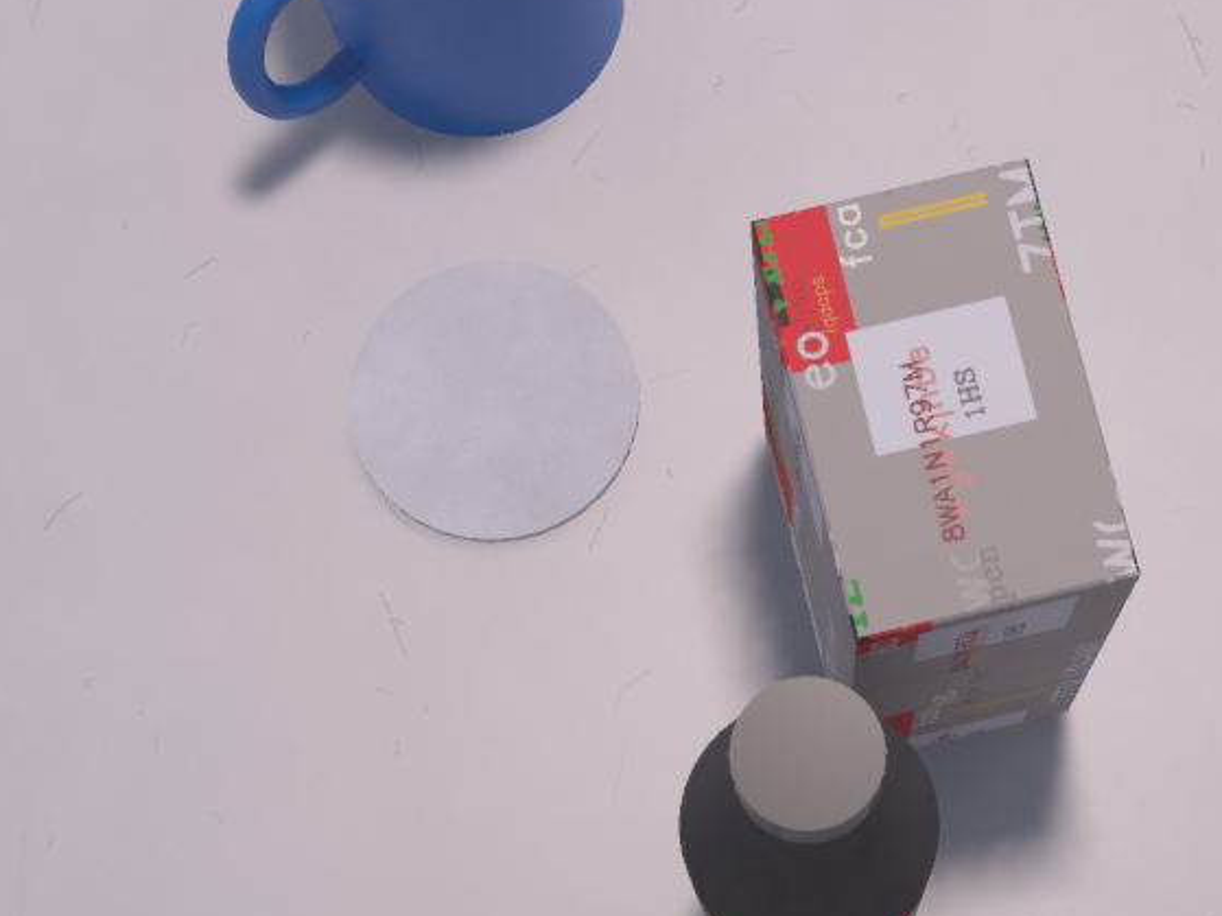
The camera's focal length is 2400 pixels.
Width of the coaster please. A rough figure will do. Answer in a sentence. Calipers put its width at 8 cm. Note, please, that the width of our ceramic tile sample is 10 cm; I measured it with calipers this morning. The width across the coaster works out to 8 cm.
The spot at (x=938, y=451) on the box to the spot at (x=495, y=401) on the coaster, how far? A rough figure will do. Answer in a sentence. A string stretched from the spot at (x=938, y=451) on the box to the spot at (x=495, y=401) on the coaster would measure 20 cm.
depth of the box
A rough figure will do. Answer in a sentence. The box is at a depth of 51 cm.
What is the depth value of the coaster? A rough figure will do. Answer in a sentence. The depth at the coaster is 66 cm.
